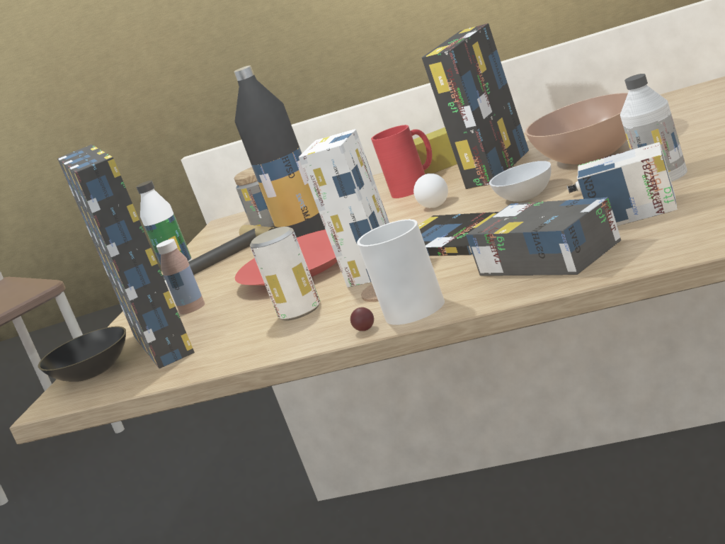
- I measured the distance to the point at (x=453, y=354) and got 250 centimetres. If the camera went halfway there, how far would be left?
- 125 centimetres
